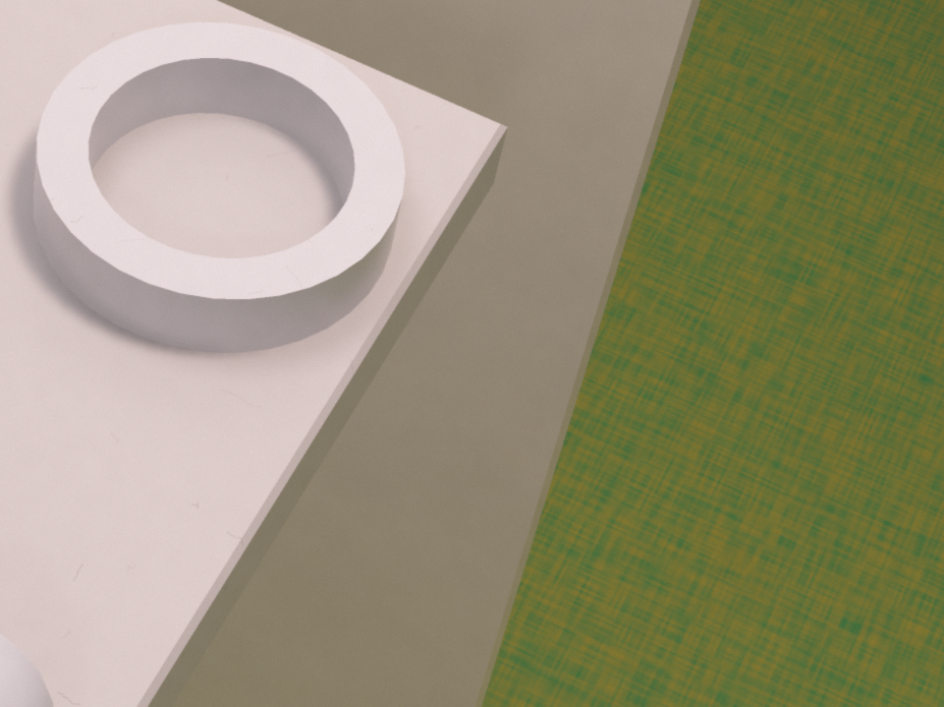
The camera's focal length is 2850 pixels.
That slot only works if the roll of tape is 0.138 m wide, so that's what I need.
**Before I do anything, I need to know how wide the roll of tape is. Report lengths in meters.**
0.103 m

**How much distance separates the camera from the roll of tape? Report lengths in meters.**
0.78 m

